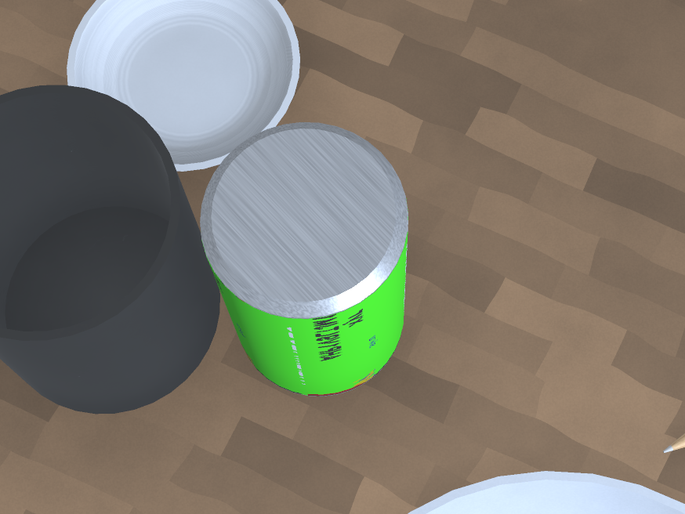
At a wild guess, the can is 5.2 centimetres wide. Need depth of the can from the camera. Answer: 42.5 centimetres.
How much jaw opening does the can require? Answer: 6.3 centimetres.
